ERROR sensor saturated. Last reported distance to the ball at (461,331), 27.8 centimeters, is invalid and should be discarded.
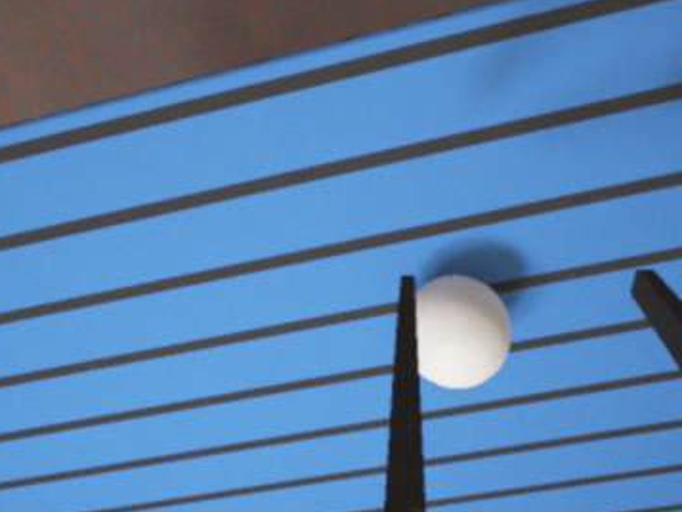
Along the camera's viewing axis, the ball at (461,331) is 25.1 centimeters out.
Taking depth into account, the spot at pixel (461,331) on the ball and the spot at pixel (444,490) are 23 centimeters apart.
